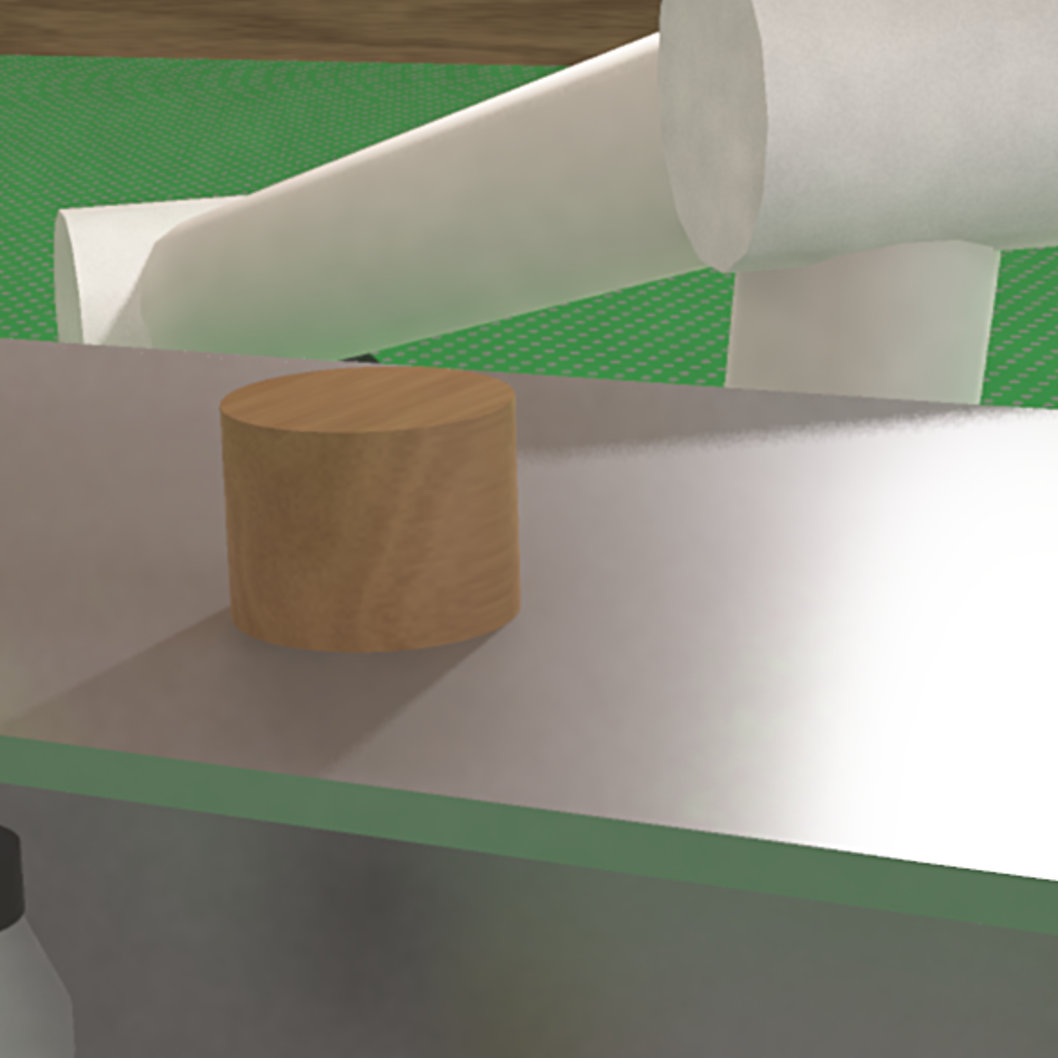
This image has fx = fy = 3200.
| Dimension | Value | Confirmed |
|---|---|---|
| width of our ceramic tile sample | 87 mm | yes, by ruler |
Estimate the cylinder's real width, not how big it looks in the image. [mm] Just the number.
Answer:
41
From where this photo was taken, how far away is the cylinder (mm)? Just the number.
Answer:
438
